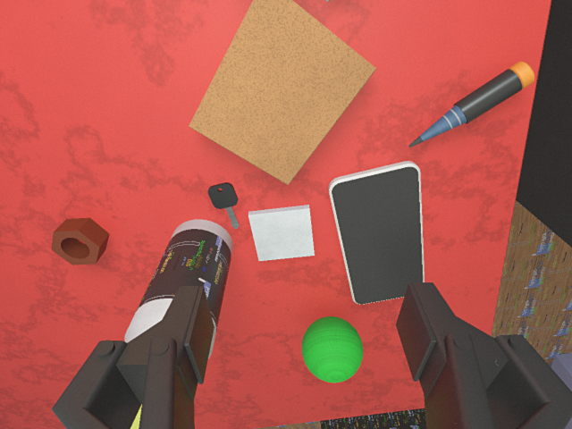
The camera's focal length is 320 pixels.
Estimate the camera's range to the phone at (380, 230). Looks like 29.5 centimeters.
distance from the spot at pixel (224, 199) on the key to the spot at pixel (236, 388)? Approximately 31.5 centimeters.
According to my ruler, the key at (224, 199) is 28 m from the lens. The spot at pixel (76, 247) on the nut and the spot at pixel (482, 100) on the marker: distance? Roughly 36.1 centimeters in a straight line.
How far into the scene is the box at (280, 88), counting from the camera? Looks like 21.3 centimeters.
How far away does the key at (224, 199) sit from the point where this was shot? I think there's been a mix-up: it looks like 28.2 centimeters, not 28 m.
